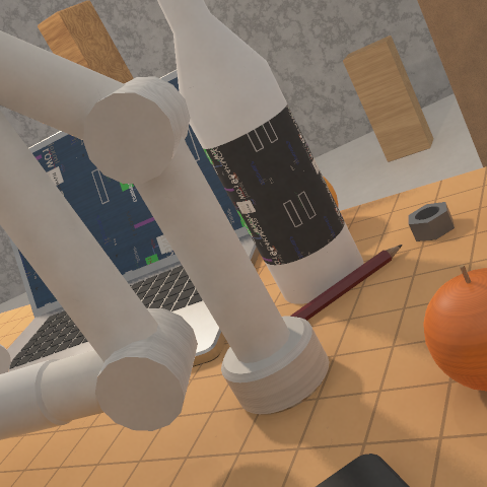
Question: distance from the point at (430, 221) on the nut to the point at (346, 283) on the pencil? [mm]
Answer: 84

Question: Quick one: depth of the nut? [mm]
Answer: 515

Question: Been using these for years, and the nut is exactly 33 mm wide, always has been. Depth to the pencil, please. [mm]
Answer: 522

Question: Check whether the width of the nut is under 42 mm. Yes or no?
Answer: yes

